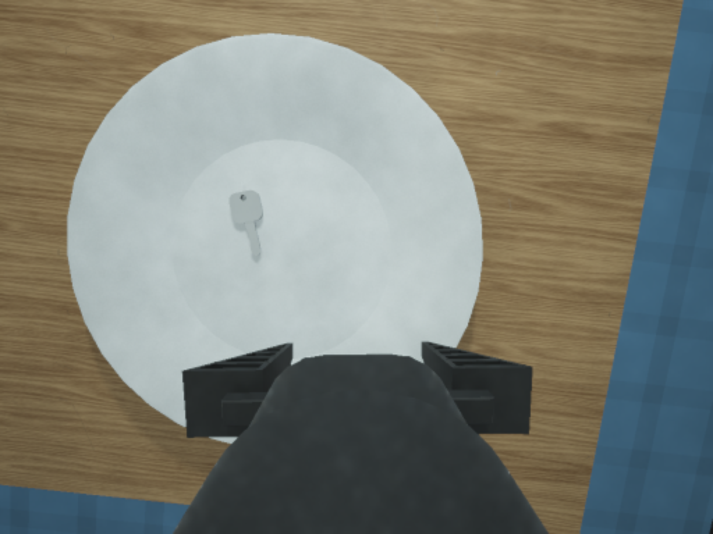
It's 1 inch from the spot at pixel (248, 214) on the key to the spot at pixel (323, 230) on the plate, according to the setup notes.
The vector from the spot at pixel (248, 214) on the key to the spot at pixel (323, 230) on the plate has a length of 1 inch.
